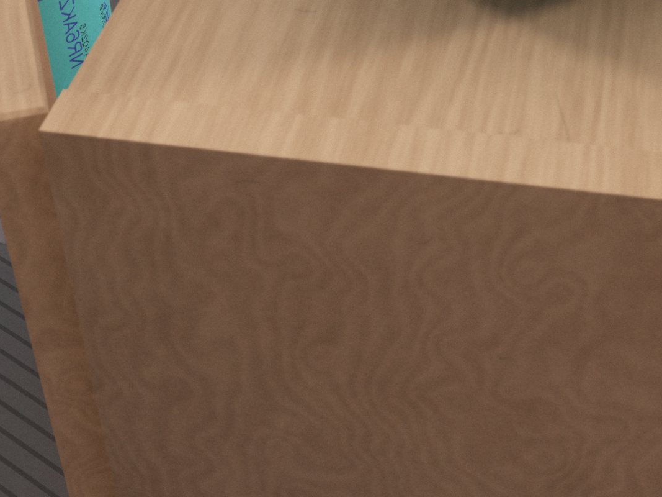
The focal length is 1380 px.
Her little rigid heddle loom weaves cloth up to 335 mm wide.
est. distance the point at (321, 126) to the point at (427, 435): 77 mm
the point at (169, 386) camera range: 307 mm
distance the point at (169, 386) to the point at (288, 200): 65 mm
